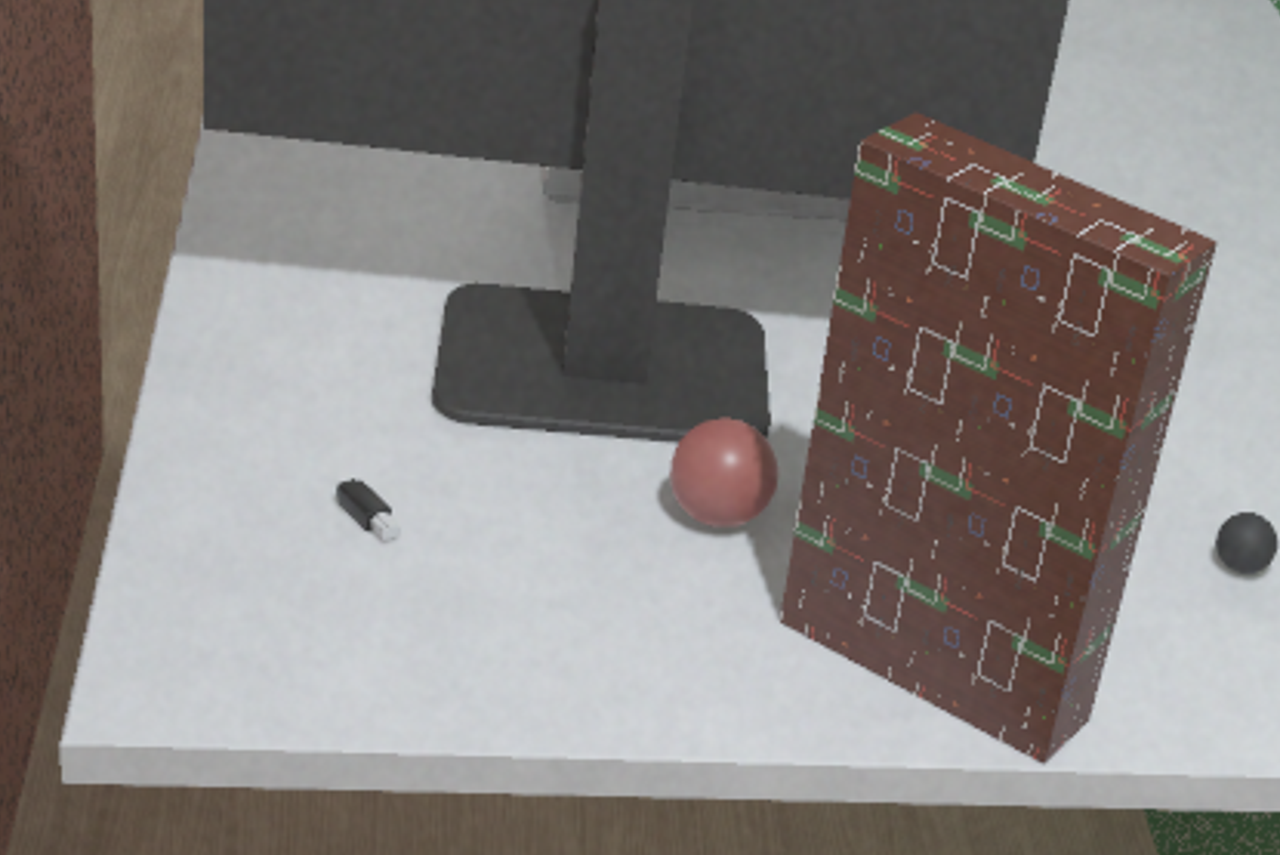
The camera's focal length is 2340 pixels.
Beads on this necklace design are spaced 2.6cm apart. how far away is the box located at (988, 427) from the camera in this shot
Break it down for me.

Physical size: about 19.2 cm
Edges: (818, 396), (1152, 485)
Size in the image = sqrt((1152 - 818)^2 + (485 - 396)^2) = 346 px
Depth = focal length * physical size / size in the image = 2340 * 19.2 / 346 = 129.8 cm
